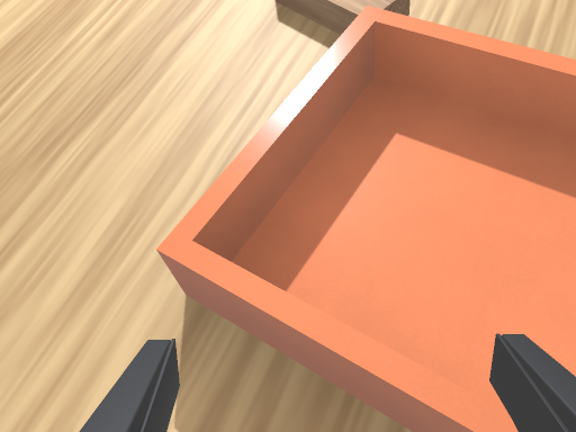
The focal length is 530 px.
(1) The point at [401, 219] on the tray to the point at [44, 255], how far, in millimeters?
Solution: 131 millimetres
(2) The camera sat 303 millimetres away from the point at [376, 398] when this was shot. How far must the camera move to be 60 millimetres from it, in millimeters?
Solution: 243 millimetres
